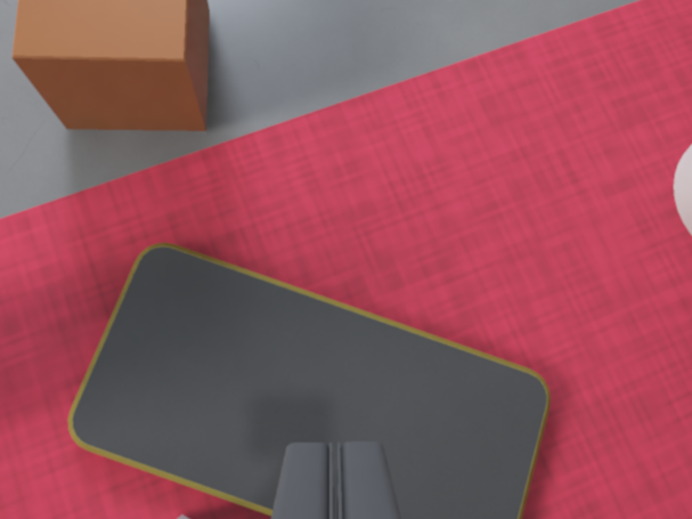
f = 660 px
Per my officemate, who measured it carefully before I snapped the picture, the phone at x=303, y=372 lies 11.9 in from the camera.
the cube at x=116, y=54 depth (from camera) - 10.6 in
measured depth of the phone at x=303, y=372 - 11.9 in
